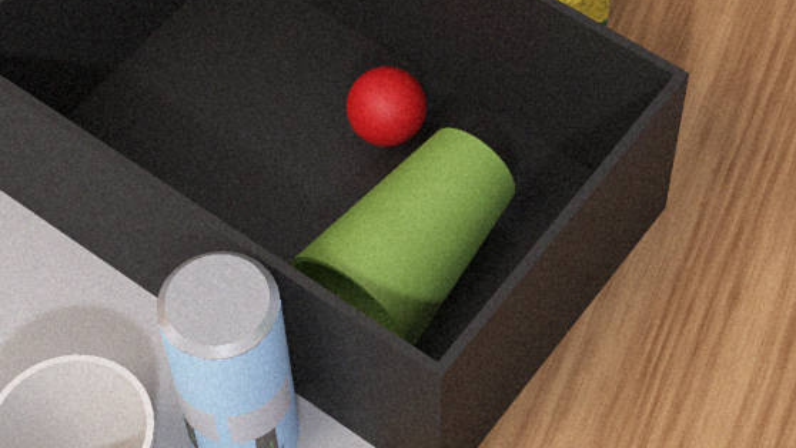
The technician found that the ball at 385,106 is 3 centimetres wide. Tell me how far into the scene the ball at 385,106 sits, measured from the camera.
69.9 centimetres.
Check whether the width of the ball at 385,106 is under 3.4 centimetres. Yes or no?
Yes.
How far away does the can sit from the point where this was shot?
56.5 centimetres.
